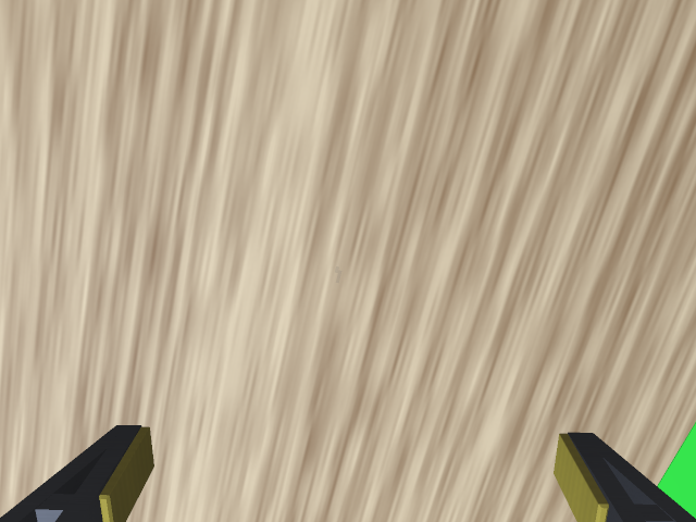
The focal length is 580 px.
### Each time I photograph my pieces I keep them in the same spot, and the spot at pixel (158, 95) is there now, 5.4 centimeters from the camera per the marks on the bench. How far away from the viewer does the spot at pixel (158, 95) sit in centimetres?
5.4

